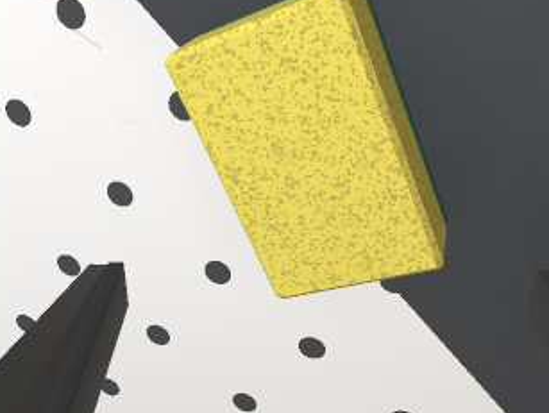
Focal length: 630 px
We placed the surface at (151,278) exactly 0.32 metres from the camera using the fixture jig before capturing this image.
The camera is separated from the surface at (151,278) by 0.32 metres.
